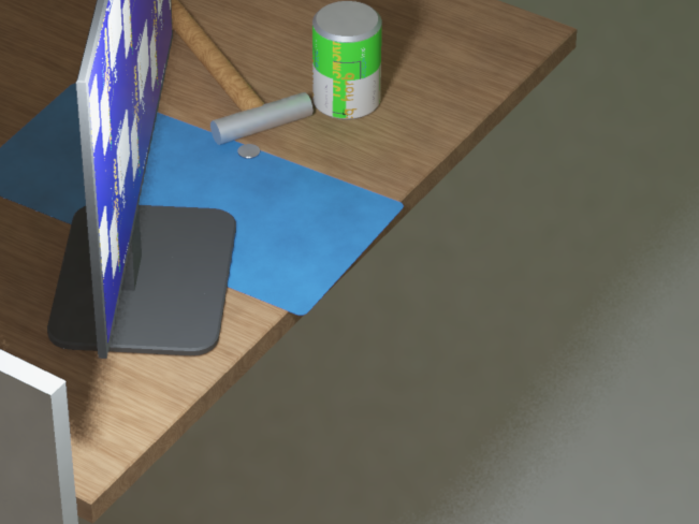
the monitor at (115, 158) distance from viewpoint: 2.3 m
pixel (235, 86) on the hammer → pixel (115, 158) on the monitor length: 0.5 m
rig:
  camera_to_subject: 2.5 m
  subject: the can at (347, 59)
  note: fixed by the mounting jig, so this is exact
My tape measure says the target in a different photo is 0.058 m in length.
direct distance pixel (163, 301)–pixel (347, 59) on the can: 0.3 m
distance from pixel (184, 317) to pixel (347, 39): 0.4 m
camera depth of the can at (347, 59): 2.5 m
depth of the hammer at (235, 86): 2.6 m
